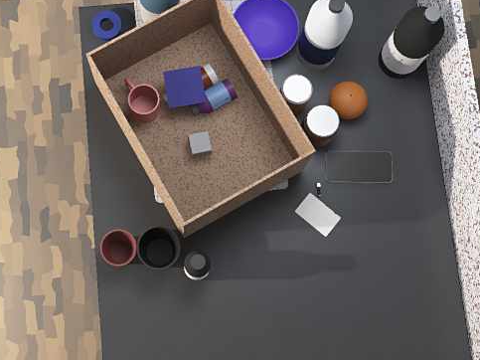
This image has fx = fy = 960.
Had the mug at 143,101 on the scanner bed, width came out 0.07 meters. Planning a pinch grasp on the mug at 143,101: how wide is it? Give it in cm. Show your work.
True size = 7.0 cm (as stated)
So the width is 7.0 cm.
